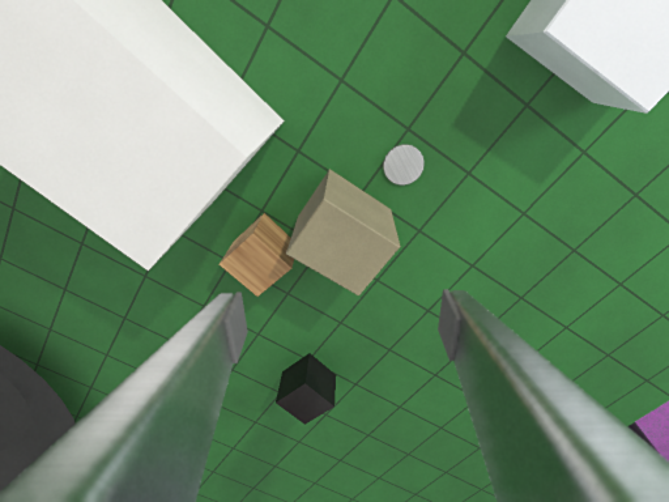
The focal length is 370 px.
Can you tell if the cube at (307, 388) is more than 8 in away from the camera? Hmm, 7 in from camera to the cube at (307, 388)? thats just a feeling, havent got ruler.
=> yes
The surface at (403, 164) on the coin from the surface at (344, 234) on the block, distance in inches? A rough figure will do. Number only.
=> 2
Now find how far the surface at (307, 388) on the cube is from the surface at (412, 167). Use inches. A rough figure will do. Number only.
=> 6
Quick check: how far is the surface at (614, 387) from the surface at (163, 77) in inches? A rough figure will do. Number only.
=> 13
